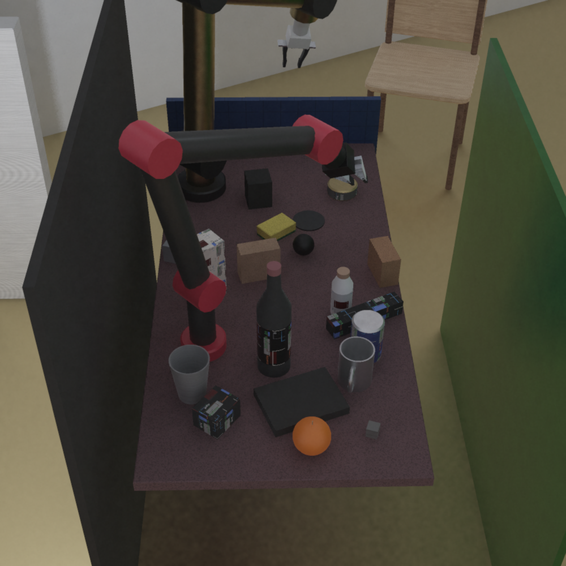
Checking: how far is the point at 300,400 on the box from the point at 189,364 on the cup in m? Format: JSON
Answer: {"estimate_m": 0.26}
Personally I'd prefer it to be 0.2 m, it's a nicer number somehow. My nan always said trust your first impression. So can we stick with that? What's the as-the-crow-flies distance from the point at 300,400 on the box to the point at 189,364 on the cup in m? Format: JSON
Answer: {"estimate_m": 0.26}
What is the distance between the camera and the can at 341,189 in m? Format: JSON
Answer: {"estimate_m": 2.52}
